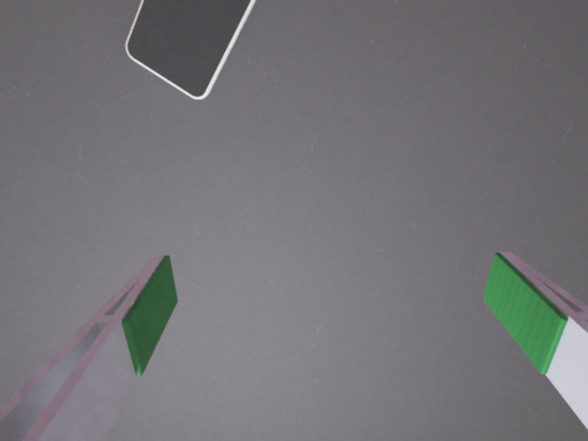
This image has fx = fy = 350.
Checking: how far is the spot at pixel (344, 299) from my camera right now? 39.8 centimeters
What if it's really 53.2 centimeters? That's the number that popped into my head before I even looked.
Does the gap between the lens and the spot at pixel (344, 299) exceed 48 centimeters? no
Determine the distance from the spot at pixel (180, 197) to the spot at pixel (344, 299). 20.8 centimeters
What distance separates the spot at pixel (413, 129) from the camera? 31.4 centimeters
